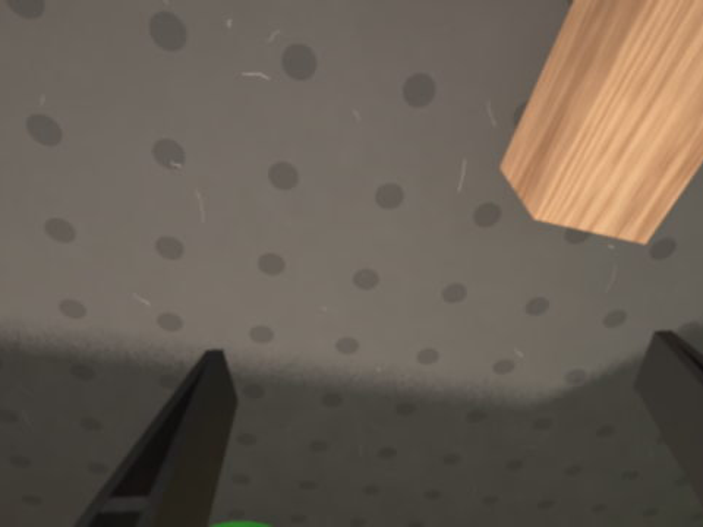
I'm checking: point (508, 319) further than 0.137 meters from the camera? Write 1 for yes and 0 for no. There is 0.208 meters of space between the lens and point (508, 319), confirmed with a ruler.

1

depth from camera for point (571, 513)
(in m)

It's 0.307 meters away.

